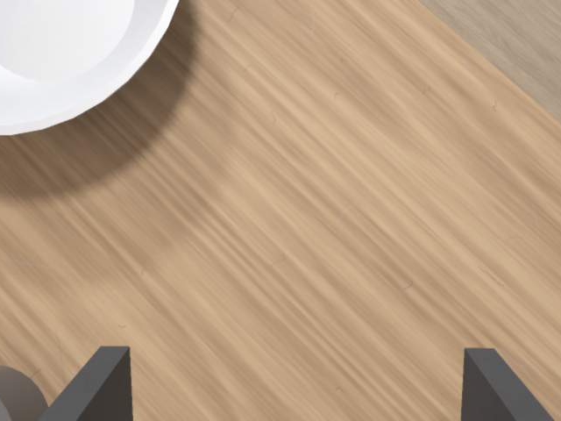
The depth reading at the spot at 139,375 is 20 cm.
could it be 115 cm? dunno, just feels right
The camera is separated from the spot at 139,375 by 20 cm.
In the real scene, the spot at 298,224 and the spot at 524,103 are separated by 9 cm, point to point.
